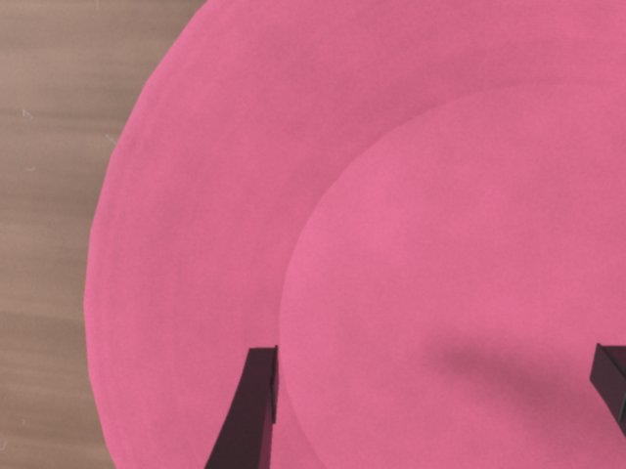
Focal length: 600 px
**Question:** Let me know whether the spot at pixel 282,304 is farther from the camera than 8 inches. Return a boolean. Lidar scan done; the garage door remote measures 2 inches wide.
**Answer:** false

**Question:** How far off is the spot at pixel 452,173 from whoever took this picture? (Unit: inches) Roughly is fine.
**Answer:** ~6 inches

